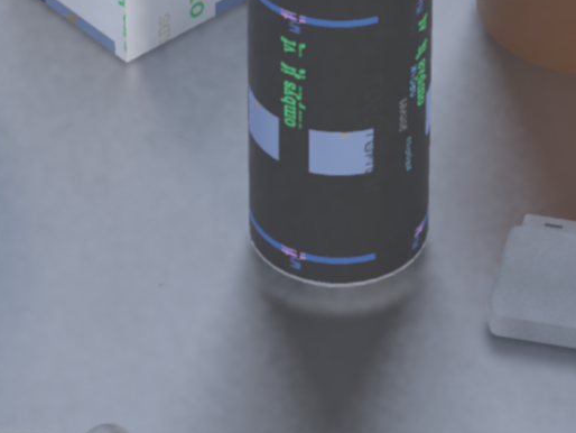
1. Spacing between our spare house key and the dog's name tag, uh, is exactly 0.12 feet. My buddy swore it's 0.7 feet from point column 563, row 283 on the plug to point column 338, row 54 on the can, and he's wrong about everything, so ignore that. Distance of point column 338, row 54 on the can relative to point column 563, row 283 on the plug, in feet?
roughly 0.3 feet
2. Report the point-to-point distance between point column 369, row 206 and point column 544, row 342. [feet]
roughly 0.2 feet
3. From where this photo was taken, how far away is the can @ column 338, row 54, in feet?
roughly 4.5 feet
